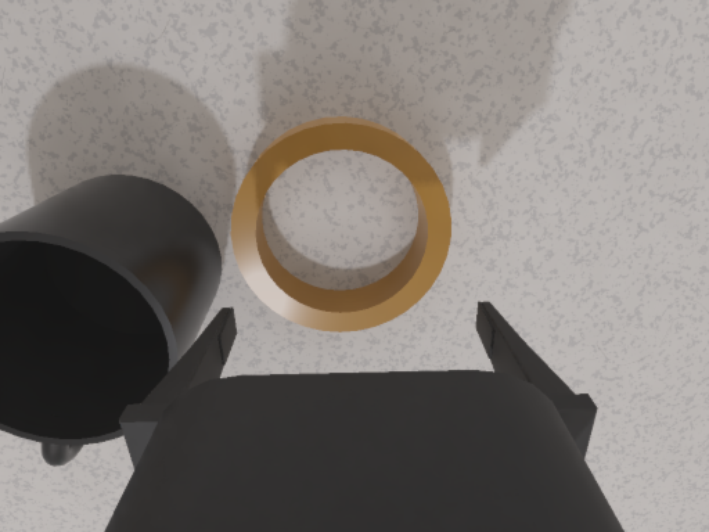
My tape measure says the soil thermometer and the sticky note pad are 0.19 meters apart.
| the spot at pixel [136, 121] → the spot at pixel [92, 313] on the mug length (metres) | 0.1 |
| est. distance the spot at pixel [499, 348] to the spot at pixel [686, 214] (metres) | 0.16 |
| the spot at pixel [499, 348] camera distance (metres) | 0.15 |
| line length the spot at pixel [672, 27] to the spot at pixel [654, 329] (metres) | 0.16 |
